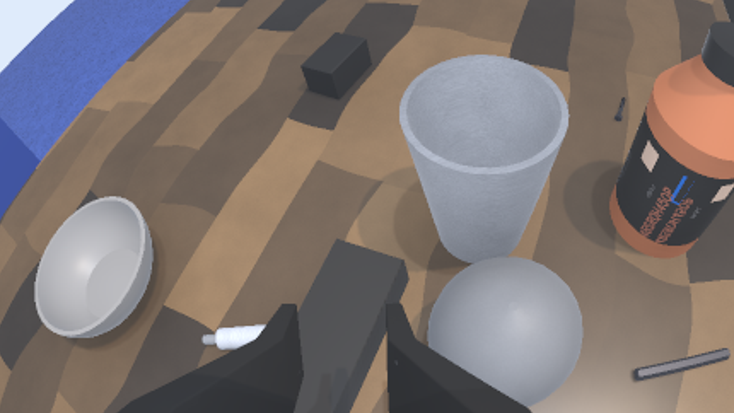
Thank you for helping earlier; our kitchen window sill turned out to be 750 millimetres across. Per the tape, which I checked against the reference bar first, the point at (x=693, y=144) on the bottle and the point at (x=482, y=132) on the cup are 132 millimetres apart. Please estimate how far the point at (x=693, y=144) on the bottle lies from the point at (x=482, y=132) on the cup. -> 132 millimetres
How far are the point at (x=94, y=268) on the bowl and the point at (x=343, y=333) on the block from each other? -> 252 millimetres
